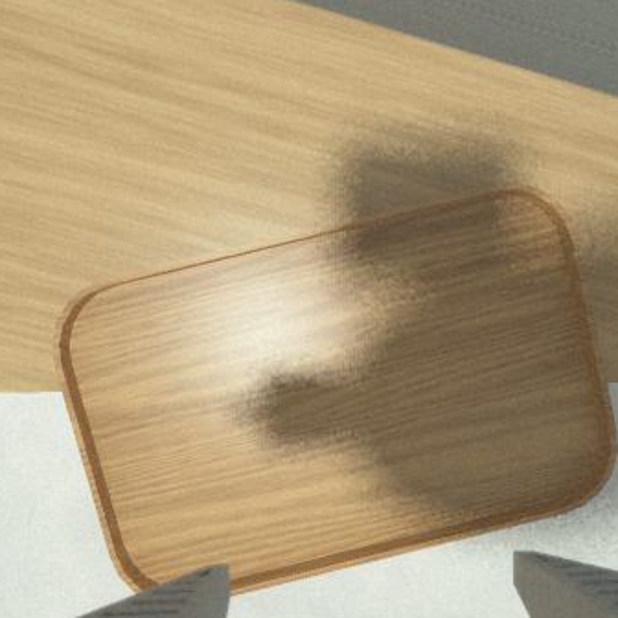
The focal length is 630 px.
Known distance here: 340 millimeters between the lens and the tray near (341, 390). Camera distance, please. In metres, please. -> 0.34 m
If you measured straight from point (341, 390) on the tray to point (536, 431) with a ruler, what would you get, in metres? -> 0.11 m
